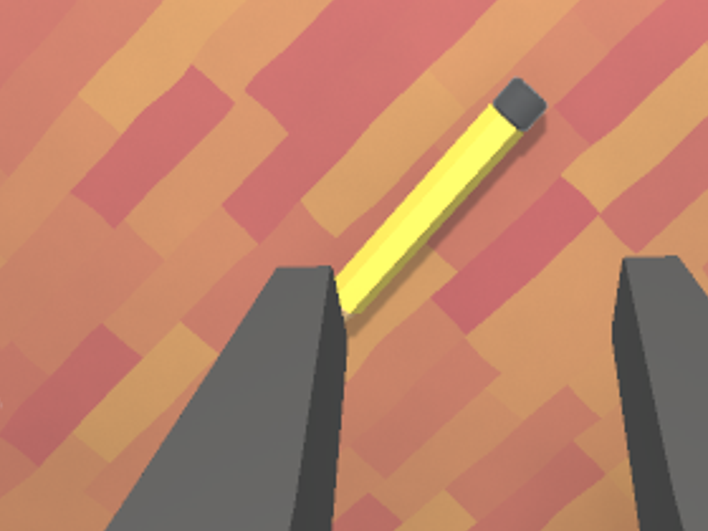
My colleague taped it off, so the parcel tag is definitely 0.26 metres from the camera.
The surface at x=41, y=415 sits 0.245 metres from the camera.
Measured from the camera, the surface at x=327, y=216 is 0.215 metres away.
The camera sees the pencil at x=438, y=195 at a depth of 0.199 metres.
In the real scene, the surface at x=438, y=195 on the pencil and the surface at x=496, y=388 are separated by 0.057 metres, point to point.
